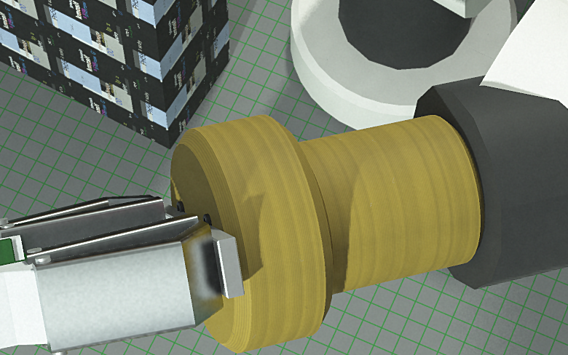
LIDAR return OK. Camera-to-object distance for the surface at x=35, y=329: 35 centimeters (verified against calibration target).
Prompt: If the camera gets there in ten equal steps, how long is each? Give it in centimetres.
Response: 3.5 centimeters

